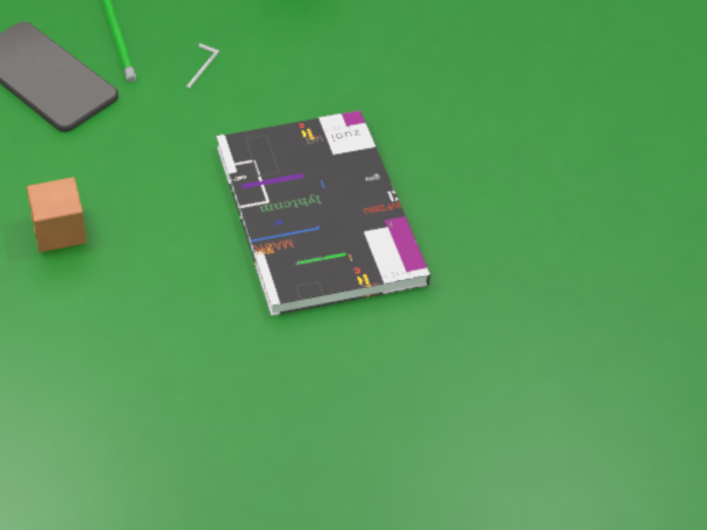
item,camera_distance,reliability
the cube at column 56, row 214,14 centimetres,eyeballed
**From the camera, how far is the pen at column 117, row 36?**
148 centimetres.

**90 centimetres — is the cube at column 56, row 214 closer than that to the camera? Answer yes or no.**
No.

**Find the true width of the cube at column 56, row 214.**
4 centimetres.

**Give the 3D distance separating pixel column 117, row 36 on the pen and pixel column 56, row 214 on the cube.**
27 centimetres.

